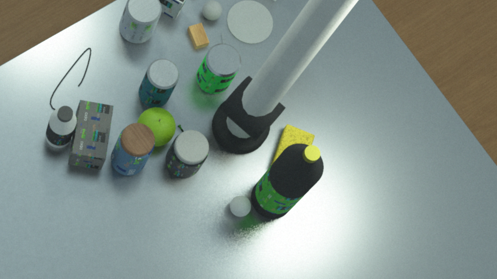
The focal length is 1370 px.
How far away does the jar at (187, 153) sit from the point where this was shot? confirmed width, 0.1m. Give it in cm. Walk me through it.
Physical size ~ 10.0 cm (as stated)
Edge pixels: (172, 143), (202, 163)
Size in the image = sqrt((202 - 172)**2 + (163 - 143)**2) = 36 px
Depth = focal length * physical size / size in the image = 1370 * 10.0 / 36 = 380.6 cm
